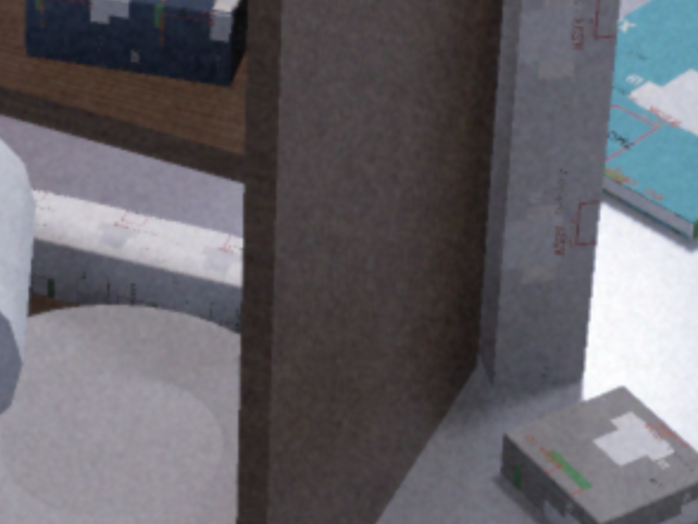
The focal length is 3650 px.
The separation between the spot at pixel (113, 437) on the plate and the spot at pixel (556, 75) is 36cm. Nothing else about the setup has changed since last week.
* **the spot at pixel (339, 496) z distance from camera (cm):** 219
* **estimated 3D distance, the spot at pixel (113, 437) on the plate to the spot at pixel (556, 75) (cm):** 36
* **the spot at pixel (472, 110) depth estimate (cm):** 223
